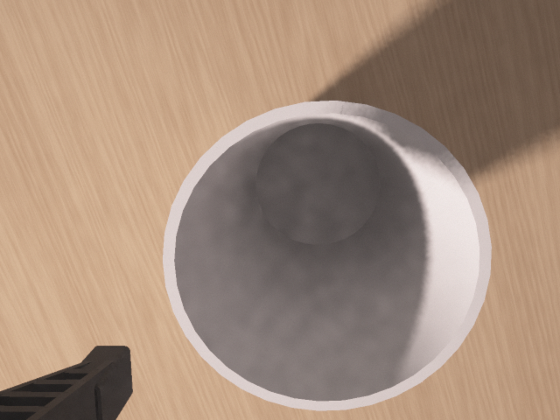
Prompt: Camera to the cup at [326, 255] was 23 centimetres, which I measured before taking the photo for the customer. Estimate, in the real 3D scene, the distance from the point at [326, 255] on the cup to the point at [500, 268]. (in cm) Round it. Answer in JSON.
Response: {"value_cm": 8}

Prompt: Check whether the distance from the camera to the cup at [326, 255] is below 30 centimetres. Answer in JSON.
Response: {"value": true}

